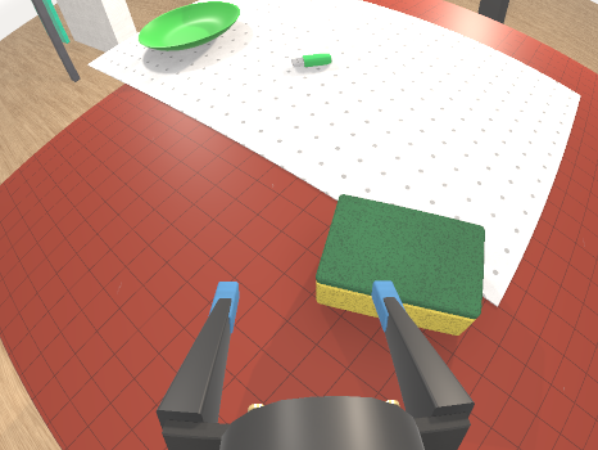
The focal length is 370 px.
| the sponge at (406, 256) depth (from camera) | 20 cm |
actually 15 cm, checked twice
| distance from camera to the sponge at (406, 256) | 15 cm |
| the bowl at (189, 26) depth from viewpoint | 34 cm |
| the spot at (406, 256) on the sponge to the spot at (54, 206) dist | 22 cm |
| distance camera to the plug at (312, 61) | 27 cm |
